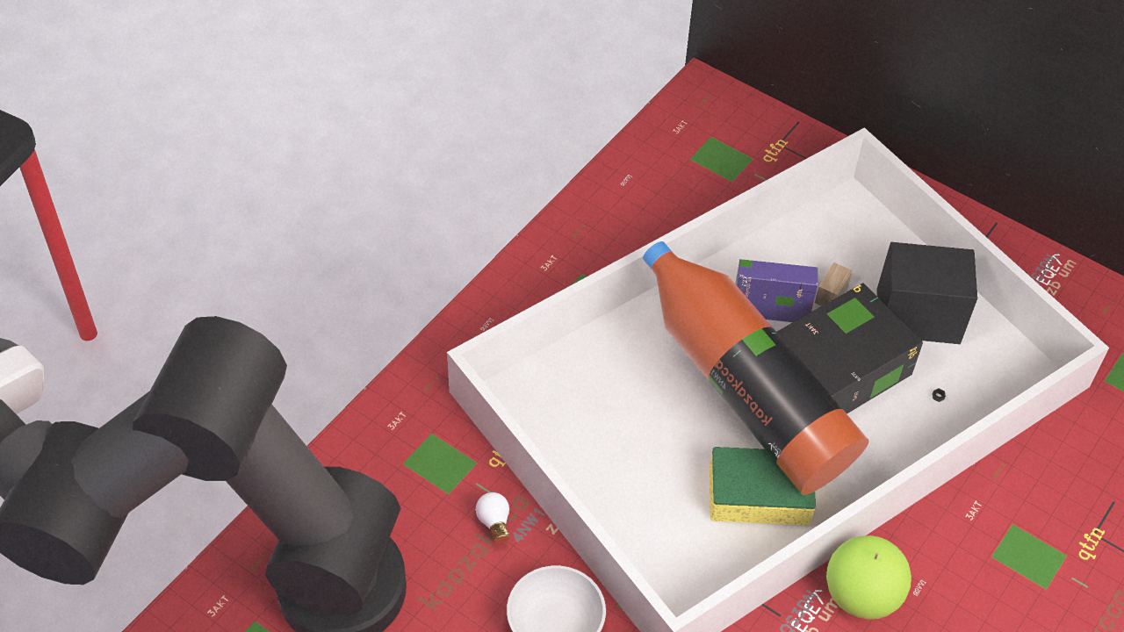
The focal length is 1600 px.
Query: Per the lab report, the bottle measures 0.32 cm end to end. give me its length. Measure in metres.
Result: 0.32 cm can't be right. It looks like about 0.32 m.
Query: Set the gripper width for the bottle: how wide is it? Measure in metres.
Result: 0.09 m
